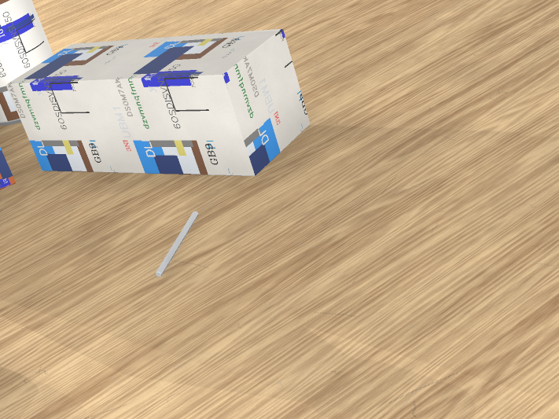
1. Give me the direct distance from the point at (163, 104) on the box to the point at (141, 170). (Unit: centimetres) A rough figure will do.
6 centimetres
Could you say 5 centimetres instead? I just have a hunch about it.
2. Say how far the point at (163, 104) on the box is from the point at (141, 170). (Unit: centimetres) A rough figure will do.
Estimated: 6 centimetres.
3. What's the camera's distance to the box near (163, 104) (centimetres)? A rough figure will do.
Somewhere near 66 centimetres.
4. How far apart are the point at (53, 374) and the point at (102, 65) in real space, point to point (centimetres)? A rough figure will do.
About 26 centimetres.
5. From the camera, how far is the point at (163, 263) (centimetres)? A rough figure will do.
Around 57 centimetres.
